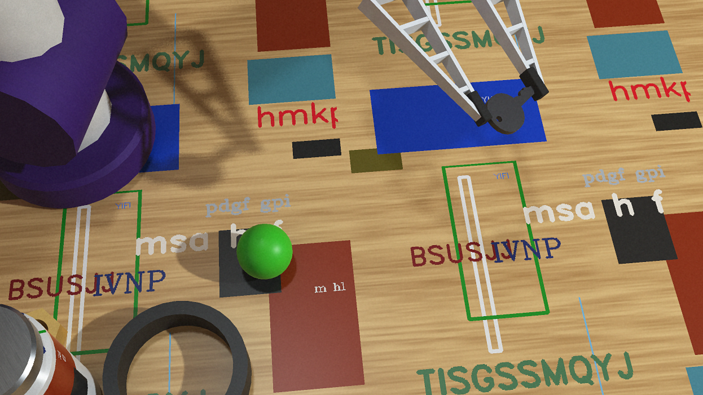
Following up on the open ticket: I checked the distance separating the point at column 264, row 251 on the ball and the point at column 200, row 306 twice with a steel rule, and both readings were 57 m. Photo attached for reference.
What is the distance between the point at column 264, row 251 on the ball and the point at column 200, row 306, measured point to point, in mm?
57 m can't be right. It looks like about 57mm.

